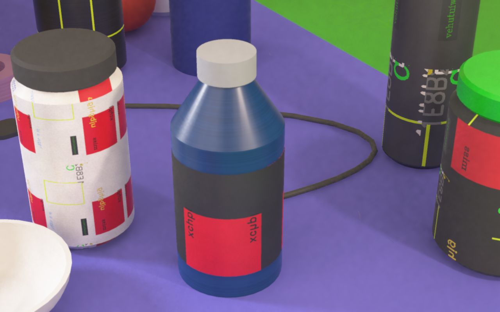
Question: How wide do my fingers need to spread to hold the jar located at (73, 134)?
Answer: About 60 mm

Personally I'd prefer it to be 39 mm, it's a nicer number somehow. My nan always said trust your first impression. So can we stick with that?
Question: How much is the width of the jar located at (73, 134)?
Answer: About 60 mm

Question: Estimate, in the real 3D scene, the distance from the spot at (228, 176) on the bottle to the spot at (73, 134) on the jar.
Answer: About 93 mm

